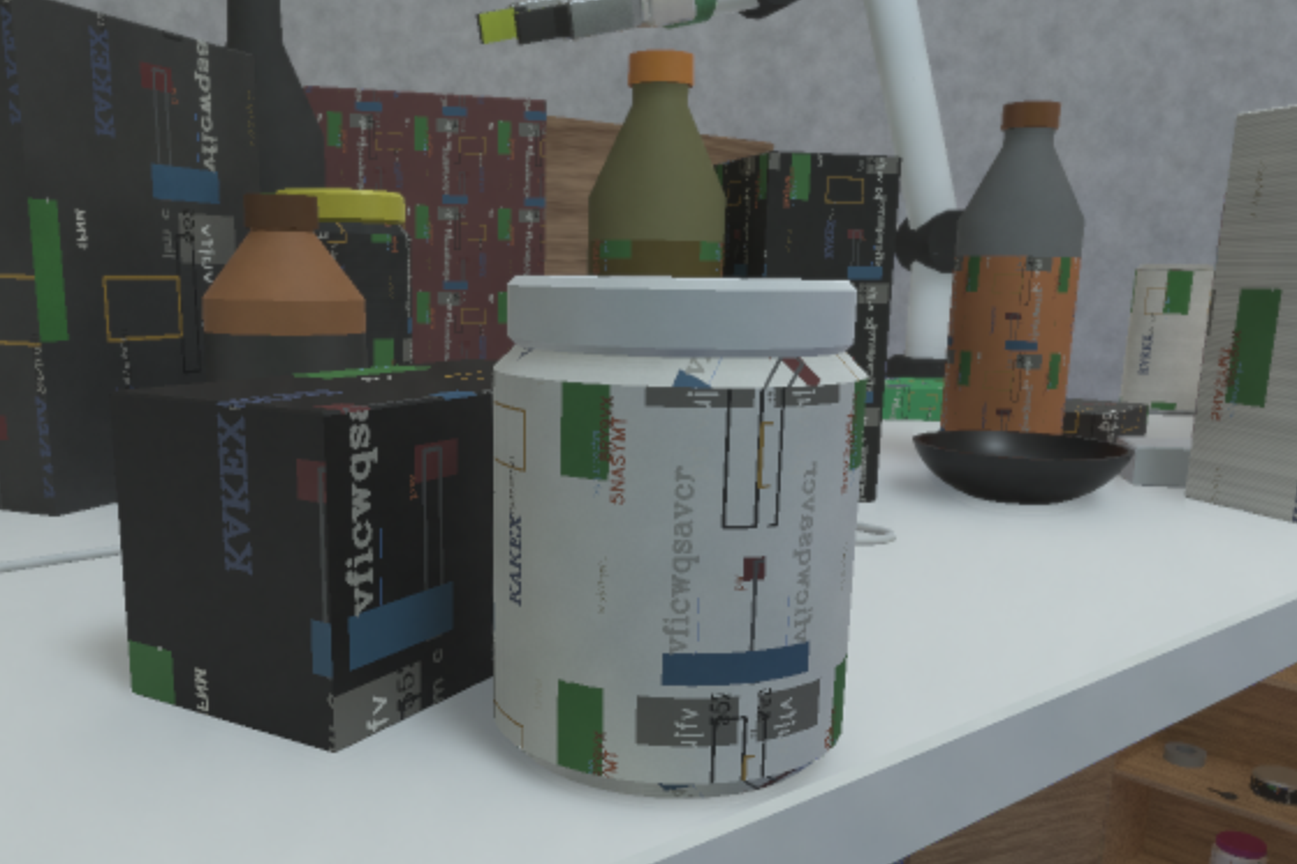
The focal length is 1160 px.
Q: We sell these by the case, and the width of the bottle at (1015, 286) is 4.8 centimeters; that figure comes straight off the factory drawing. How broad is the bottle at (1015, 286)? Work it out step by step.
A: True span = 4.8 cm (as stated)
Answer: 4.8 cm
